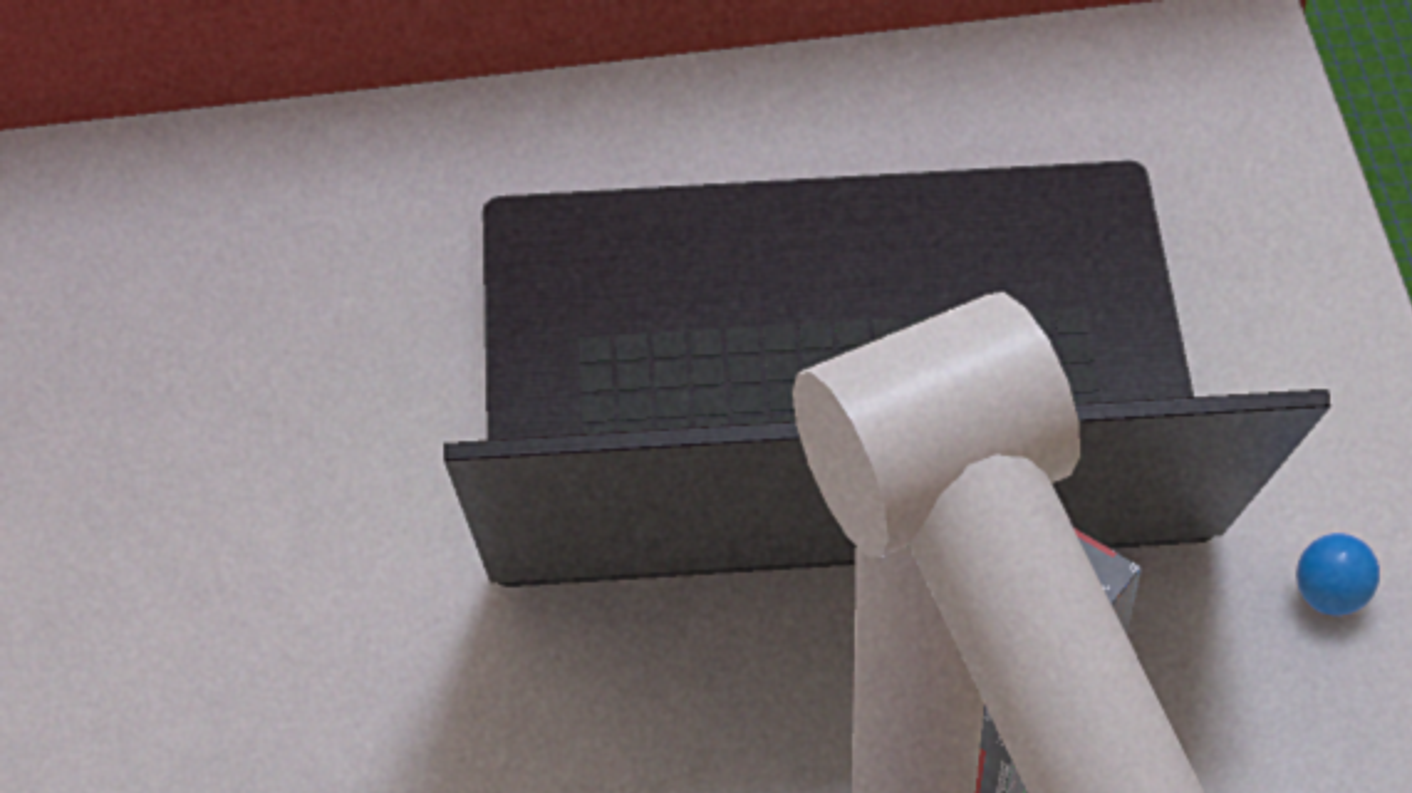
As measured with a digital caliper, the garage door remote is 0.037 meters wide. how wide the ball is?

Width-wise, the ball comes in at 0.038 meters.

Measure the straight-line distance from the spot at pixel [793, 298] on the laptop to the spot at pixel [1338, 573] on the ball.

The 3D distance between the spot at pixel [793, 298] on the laptop and the spot at pixel [1338, 573] on the ball comes to 0.319 meters.

